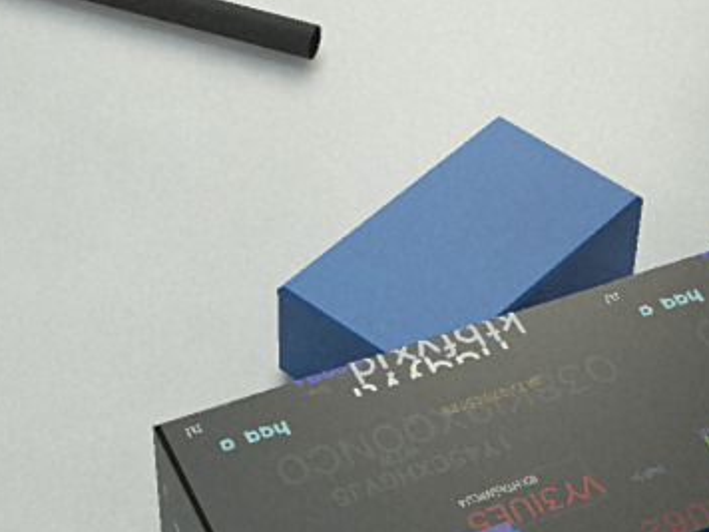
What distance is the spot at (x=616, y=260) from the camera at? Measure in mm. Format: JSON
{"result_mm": 370}
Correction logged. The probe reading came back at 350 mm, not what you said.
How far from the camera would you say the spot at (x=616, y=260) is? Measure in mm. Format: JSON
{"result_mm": 350}
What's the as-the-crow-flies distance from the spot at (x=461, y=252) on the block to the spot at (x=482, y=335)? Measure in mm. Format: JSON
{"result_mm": 35}
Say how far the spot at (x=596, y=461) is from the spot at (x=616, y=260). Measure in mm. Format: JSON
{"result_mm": 65}
